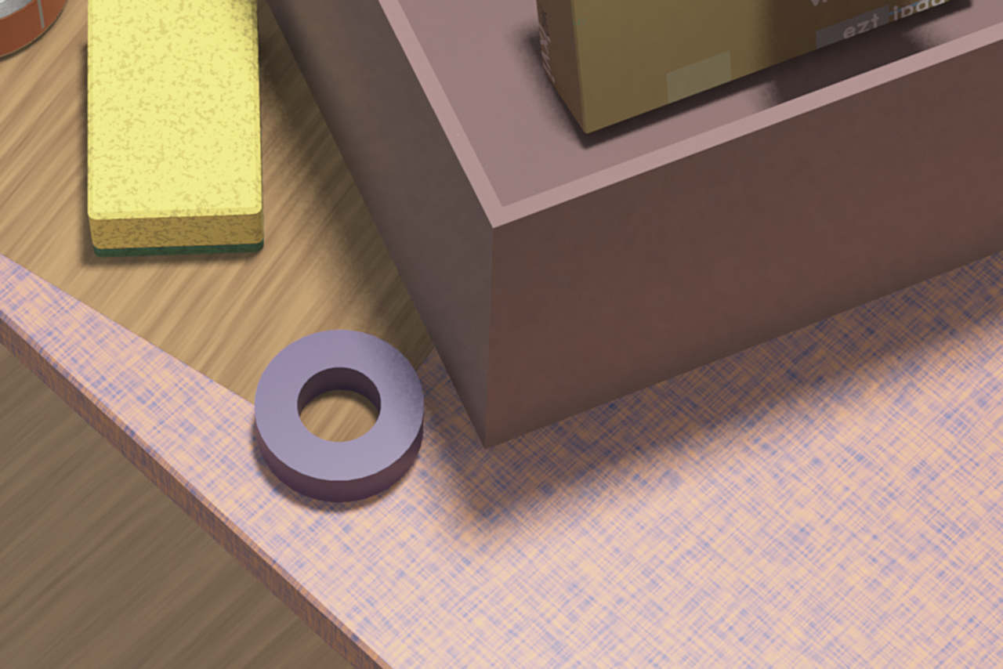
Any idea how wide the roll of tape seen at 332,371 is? 0.06 metres
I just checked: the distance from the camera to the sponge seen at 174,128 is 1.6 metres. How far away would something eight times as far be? 12.8 metres
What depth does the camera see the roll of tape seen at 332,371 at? 1.57 metres
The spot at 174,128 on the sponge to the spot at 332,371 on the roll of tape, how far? 0.13 metres
